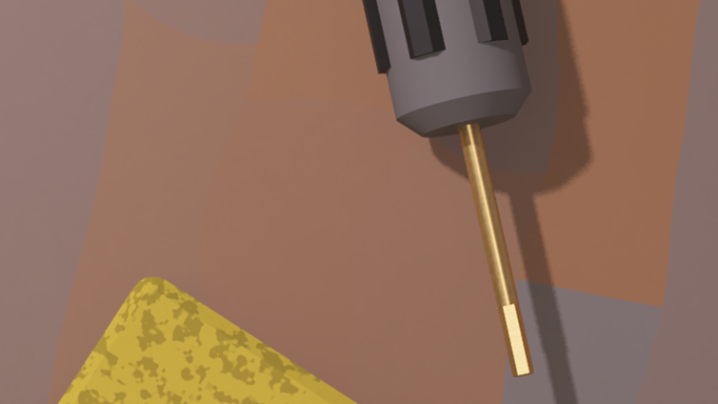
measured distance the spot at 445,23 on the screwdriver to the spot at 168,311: 6 centimeters
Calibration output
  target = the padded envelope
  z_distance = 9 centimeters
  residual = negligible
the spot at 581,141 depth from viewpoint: 53 centimeters
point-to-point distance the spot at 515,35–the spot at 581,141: 2 centimeters
